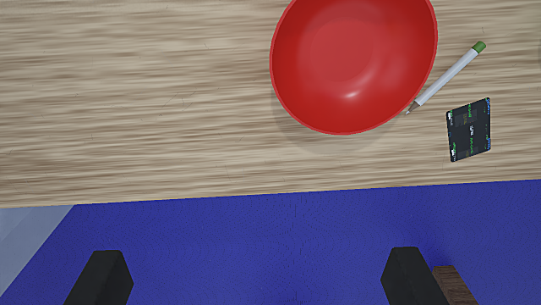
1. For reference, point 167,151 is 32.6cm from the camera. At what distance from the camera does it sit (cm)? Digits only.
32.6
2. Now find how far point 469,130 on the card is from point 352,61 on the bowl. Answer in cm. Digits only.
16.1
